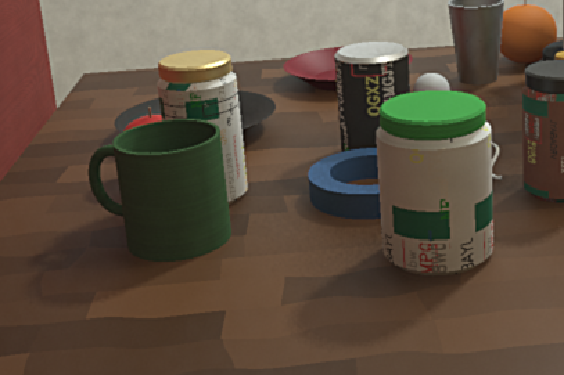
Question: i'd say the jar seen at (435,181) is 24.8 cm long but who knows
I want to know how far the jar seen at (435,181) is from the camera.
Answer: 70.4 cm

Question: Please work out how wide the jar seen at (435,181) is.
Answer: 8.3 cm

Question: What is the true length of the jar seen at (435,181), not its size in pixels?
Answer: 14 cm

